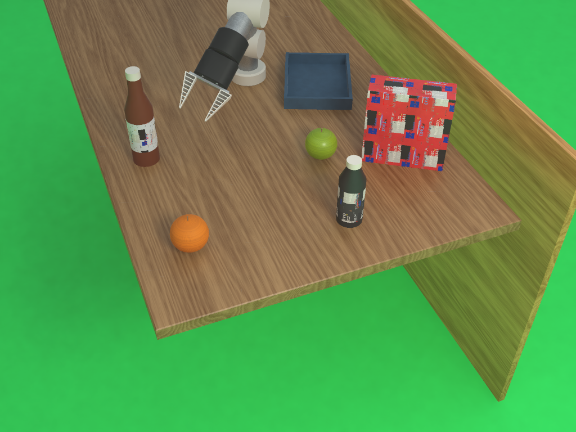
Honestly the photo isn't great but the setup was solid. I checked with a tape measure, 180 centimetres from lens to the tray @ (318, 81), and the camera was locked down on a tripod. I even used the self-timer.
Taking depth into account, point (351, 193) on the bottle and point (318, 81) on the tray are 52 centimetres apart.
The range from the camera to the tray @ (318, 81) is 180 centimetres.
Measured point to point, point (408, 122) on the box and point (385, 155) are 10 centimetres apart.
